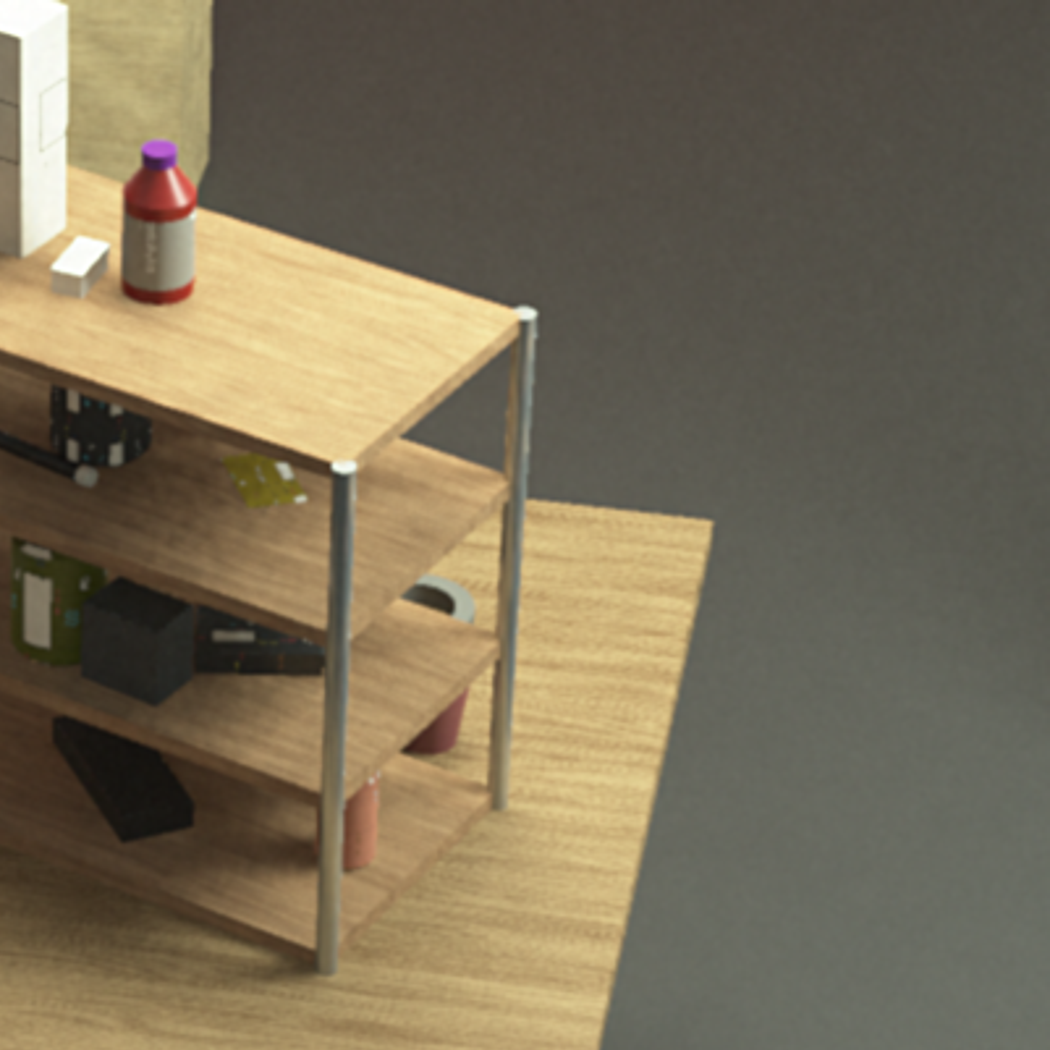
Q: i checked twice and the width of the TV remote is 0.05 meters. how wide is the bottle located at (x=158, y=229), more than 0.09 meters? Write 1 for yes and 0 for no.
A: 0
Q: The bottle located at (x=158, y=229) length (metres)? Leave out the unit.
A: 0.14
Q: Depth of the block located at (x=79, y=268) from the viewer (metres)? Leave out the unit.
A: 4.86
